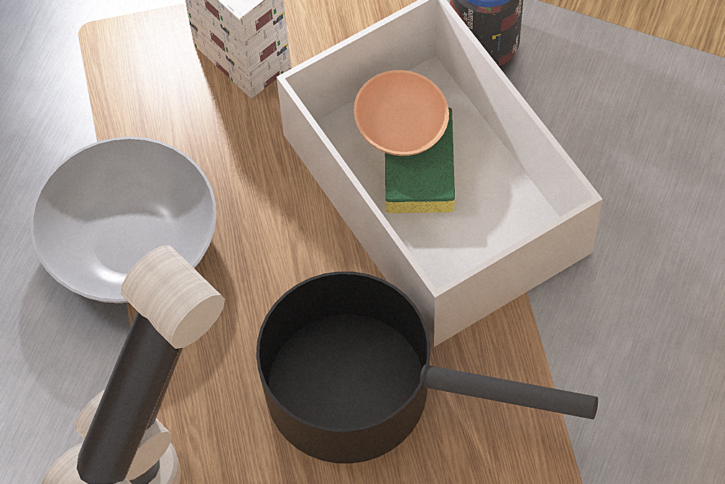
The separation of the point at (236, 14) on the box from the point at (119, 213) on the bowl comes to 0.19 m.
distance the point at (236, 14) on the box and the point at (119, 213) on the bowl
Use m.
0.19 m.

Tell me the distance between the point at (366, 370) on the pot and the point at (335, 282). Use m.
0.08 m.

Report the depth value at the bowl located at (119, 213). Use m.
1.52 m.

